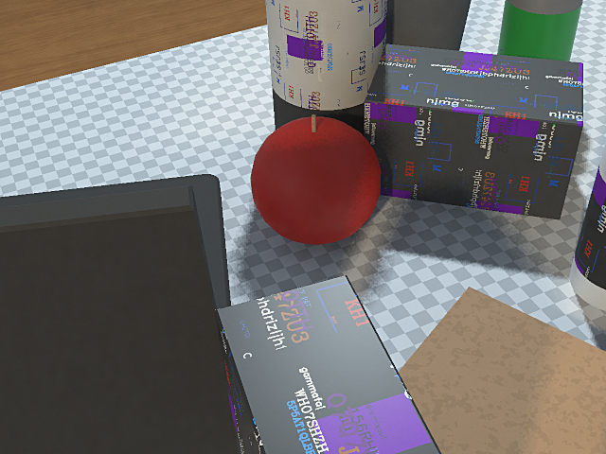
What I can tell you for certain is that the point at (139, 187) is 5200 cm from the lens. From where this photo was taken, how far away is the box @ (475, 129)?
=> 44 cm.
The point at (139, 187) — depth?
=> 5200 cm can't be right. It looks like about 48.7 cm.
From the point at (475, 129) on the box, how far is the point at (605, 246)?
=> 9.9 cm.
